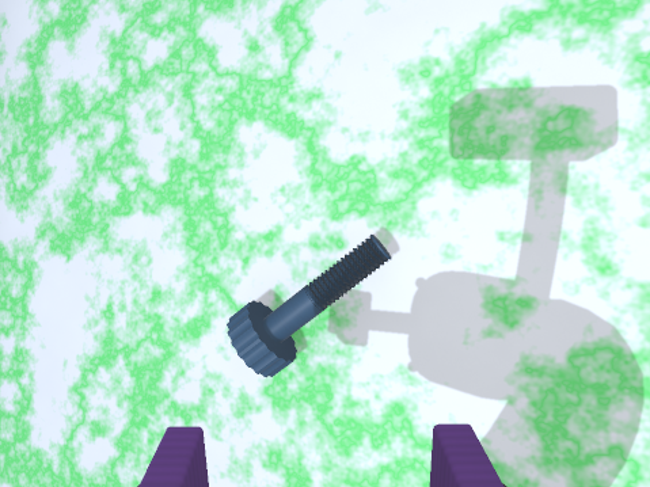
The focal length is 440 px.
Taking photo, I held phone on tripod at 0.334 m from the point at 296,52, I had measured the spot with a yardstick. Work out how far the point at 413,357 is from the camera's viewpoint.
Approx. 0.296 m
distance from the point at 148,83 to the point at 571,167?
Approx. 0.327 m
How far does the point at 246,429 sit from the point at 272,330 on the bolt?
Approx. 0.096 m
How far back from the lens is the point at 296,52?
0.334 m
